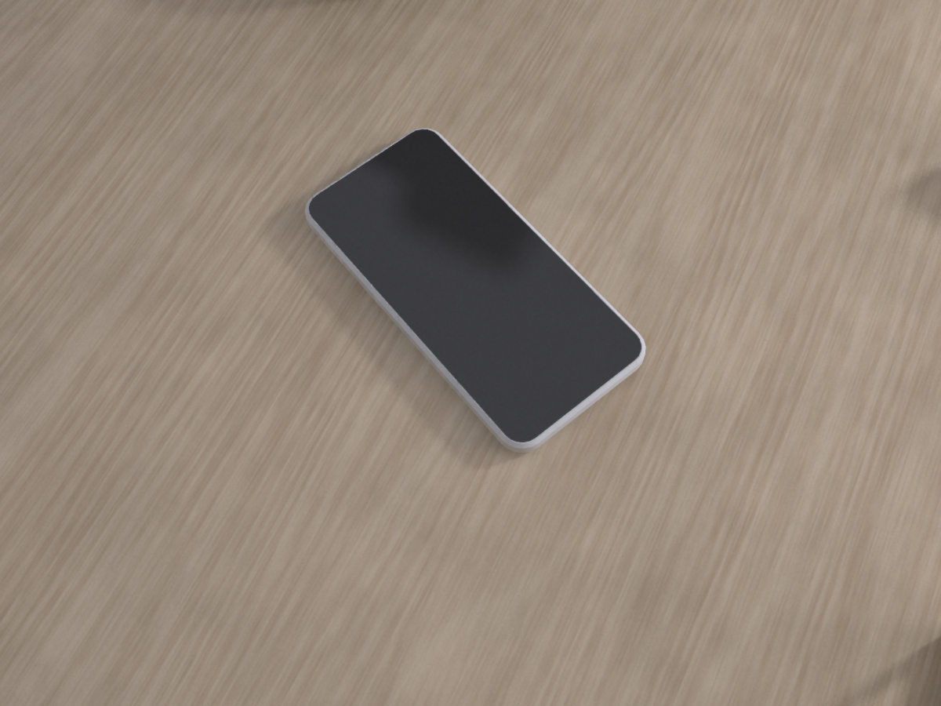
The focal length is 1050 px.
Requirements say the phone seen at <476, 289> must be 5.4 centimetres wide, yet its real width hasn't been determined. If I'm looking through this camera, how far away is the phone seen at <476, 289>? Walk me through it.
Real size ≈ 7.6 cm
Edge pixels: (410, 339), (535, 229)
Size in the image = √((535 − 410)² + (339 − 229)²) = 167 px
Distance = focal length × real size ÷ size in the image = 1050 × 7.6 ÷ 167 = 47.8 cm
